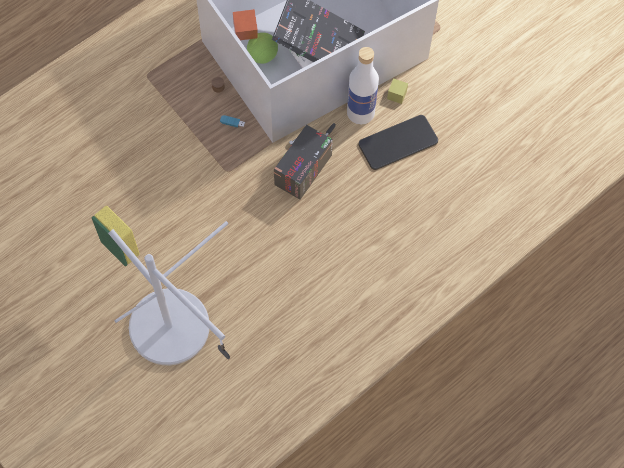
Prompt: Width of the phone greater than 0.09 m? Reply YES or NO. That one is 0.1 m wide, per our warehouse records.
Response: YES

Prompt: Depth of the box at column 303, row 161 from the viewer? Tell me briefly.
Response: 3.13 m from the camera.

